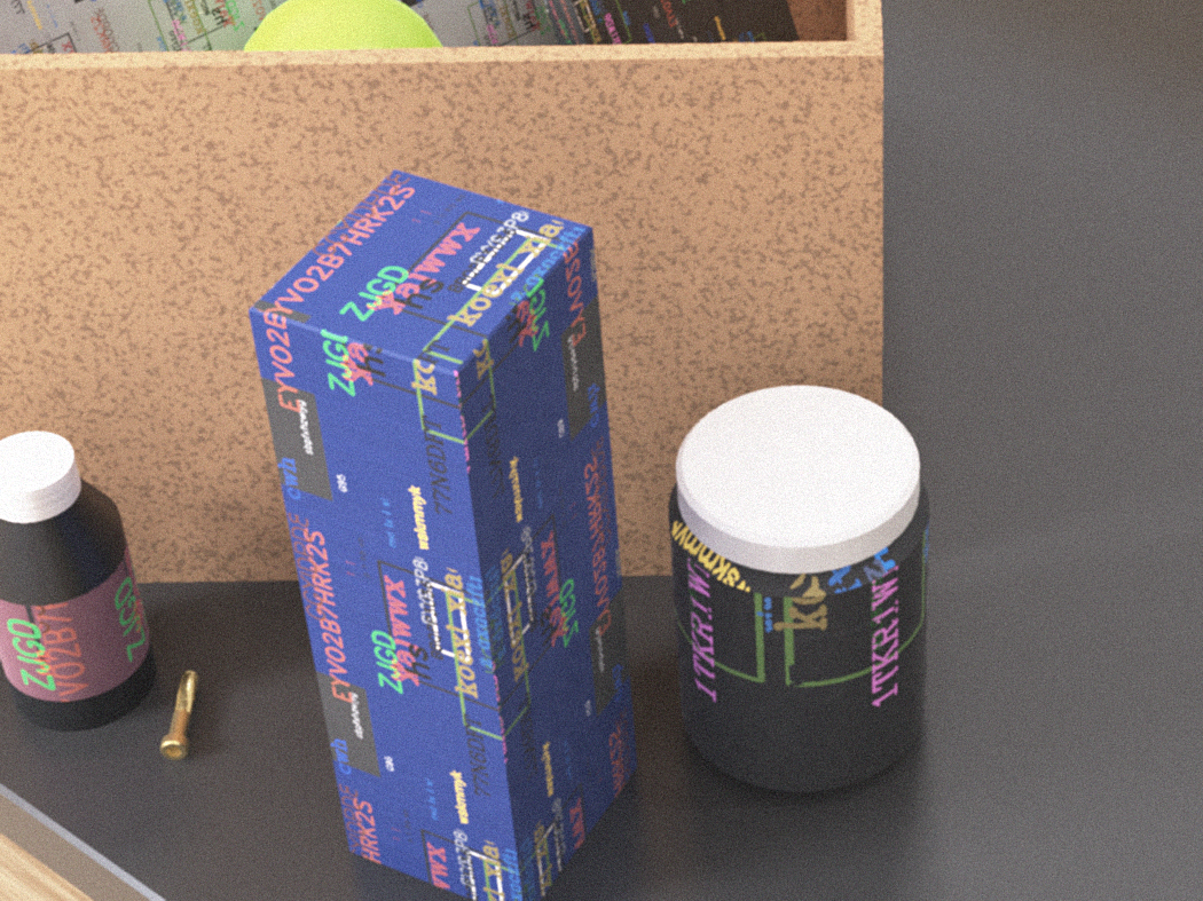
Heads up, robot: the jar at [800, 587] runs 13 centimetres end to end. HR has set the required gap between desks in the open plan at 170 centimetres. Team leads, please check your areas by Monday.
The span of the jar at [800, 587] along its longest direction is 13 centimetres.
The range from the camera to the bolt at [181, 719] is 91.8 centimetres.
